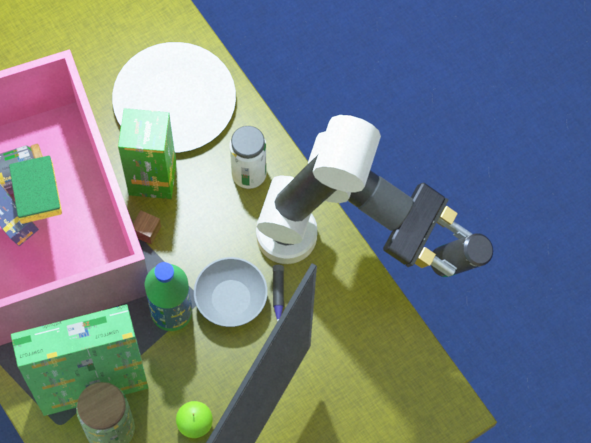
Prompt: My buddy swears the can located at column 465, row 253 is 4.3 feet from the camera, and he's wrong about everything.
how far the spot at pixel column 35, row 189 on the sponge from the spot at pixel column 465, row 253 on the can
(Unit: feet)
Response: 2.3 feet

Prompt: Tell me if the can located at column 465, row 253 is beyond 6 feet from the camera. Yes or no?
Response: Yes

